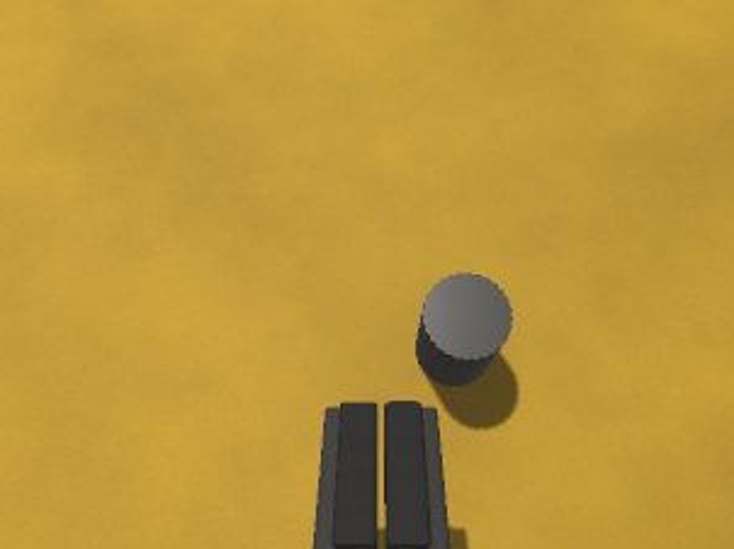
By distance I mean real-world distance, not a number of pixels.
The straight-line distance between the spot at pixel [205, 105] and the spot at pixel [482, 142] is 7.9cm.
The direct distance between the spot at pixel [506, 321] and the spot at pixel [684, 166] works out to 8.3cm.
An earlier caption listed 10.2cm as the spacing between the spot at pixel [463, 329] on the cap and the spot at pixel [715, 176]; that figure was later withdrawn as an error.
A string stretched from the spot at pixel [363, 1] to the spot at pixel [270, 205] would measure 7.2cm.
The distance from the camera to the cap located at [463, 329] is 14.7cm.
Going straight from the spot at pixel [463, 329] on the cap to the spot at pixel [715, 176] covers 9.5cm.
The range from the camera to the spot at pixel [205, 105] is 20.1cm.
